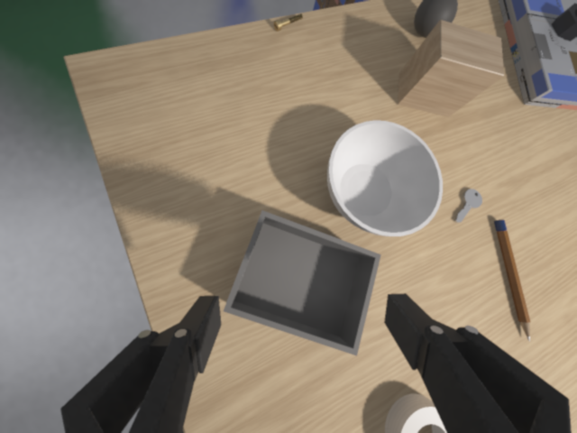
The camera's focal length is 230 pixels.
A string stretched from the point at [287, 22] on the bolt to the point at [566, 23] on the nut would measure 0.339 m.
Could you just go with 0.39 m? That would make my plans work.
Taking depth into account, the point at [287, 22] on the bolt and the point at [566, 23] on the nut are 0.339 m apart.
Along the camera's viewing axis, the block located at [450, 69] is 0.209 m out.
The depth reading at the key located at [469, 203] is 0.243 m.
